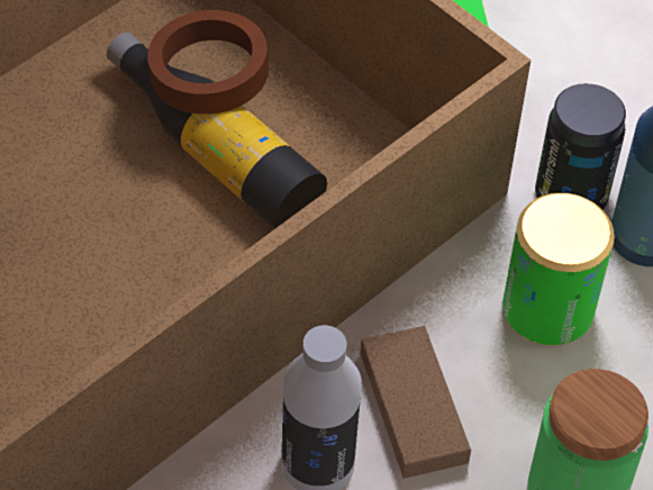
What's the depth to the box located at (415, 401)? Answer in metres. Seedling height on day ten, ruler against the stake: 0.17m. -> 1.4
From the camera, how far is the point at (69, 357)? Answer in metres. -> 1.5
